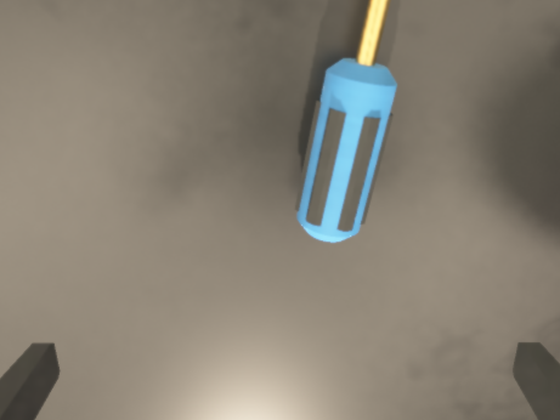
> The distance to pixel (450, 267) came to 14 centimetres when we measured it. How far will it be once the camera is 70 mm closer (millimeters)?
70
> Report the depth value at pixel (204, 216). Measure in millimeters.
133
